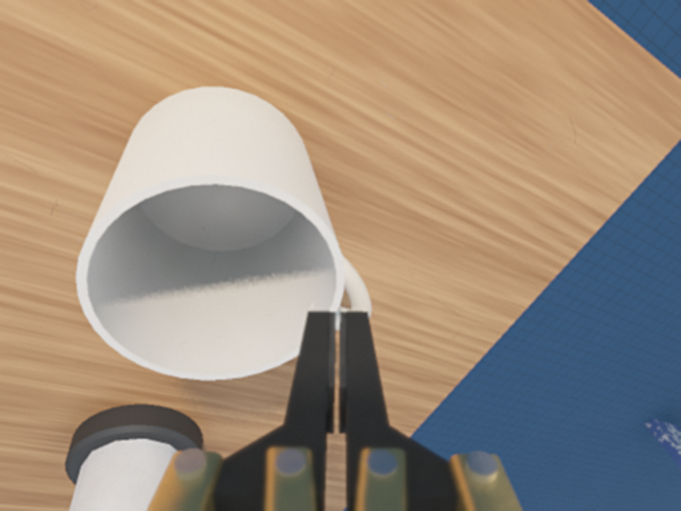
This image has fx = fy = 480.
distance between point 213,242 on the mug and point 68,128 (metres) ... 0.086
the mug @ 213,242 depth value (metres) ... 0.261
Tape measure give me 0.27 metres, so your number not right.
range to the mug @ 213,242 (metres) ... 0.27
